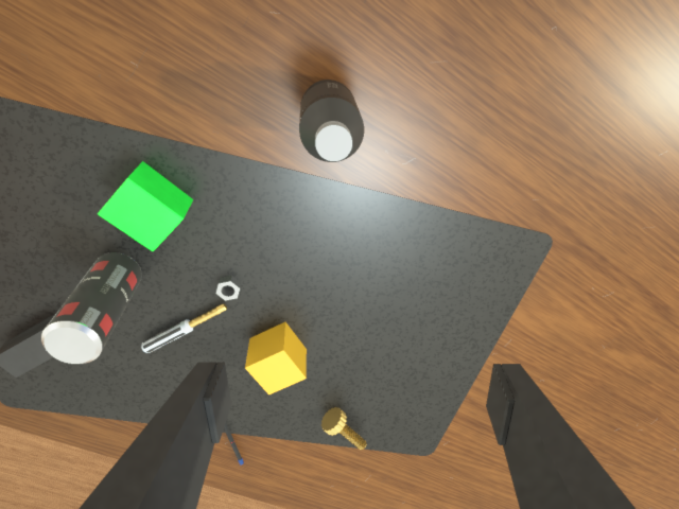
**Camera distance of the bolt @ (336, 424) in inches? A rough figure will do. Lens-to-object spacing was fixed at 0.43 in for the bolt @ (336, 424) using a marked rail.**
About 27 in, going by the photo. Is 0.43 in a typo?

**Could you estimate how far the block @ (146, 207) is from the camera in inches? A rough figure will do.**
19 in.

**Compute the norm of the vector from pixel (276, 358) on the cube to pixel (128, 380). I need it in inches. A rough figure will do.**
9 in.

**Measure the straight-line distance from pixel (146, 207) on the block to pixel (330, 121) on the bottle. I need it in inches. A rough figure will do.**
8 in.

